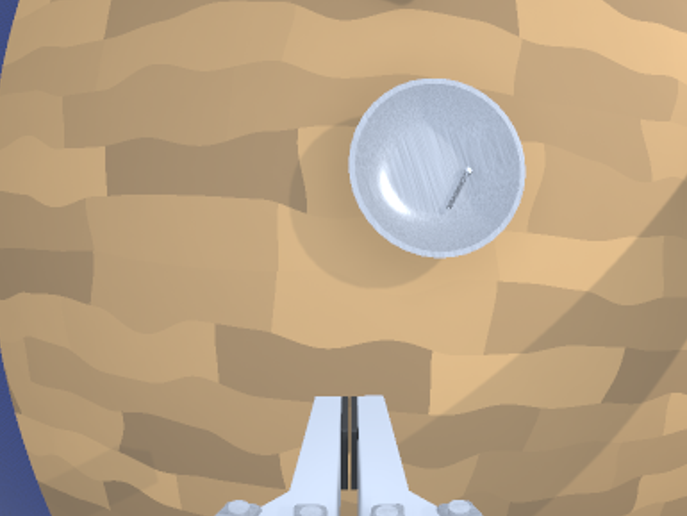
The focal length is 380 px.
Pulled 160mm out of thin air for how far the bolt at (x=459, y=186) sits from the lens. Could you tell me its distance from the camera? Approximately 198mm.
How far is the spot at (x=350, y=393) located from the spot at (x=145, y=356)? Approximately 139mm.
